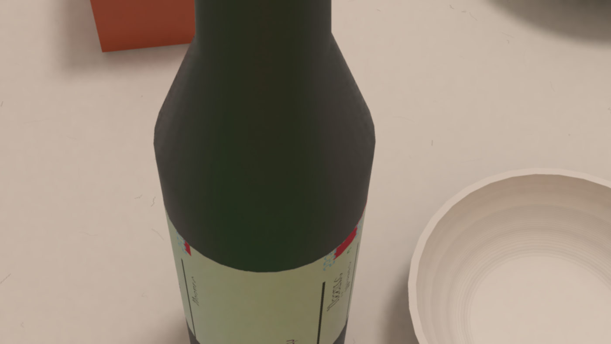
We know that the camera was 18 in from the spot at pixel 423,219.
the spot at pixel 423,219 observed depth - 18 in
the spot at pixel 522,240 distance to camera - 17.4 in
